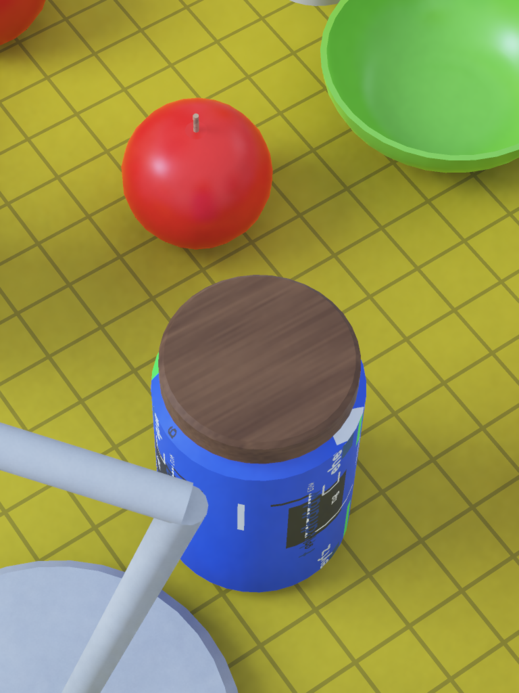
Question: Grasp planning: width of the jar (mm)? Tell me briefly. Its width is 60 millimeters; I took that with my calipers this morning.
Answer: The true width of the jar is 60 millimeters.

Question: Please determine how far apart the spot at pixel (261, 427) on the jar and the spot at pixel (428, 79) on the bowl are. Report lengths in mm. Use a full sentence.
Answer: Going straight from the spot at pixel (261, 427) on the jar to the spot at pixel (428, 79) on the bowl covers 235 millimeters.

